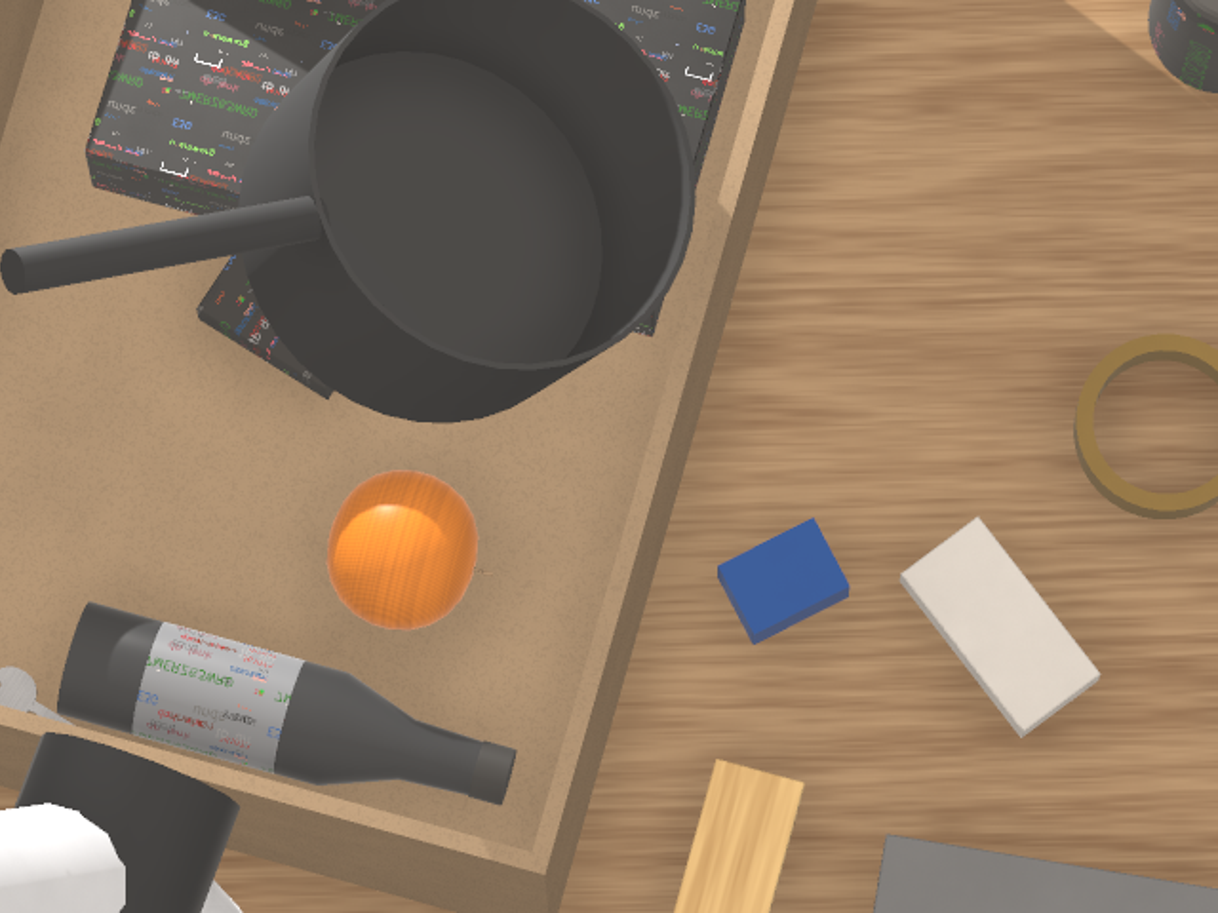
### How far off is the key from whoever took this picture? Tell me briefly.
Looks like 12.6 feet.

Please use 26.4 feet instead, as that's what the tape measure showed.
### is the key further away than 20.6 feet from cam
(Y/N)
Y

